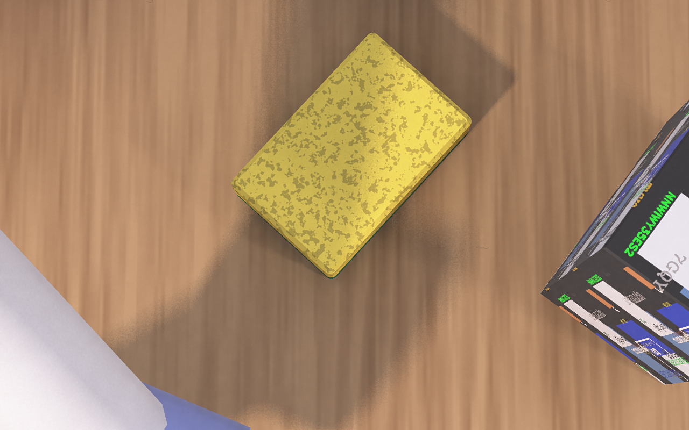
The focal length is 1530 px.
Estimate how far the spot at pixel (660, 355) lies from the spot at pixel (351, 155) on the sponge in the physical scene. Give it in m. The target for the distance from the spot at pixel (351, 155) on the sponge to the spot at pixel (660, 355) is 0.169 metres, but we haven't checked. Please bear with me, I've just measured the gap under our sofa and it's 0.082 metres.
0.147 metres
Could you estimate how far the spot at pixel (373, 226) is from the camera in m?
0.621 metres
